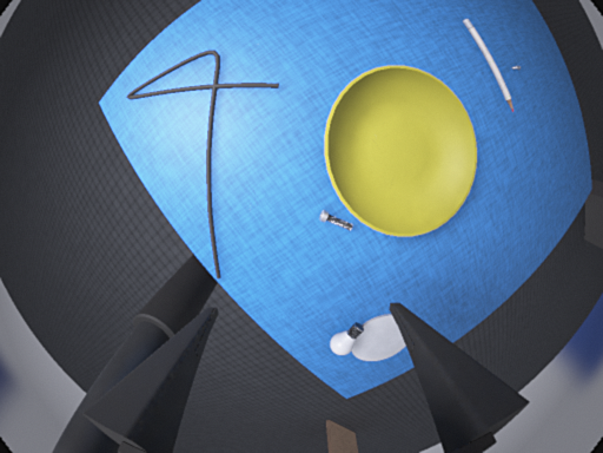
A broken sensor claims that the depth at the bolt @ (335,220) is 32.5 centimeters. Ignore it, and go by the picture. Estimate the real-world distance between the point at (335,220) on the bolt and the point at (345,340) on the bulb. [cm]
Approx. 15.9 centimetres.
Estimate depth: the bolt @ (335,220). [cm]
Approx. 23.5 centimetres.
